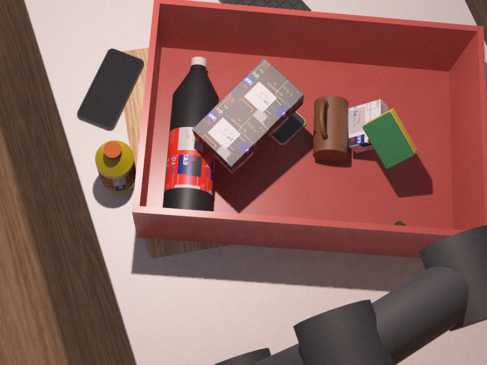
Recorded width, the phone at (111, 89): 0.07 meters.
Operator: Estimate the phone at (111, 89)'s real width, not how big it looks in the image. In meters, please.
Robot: 0.07 meters
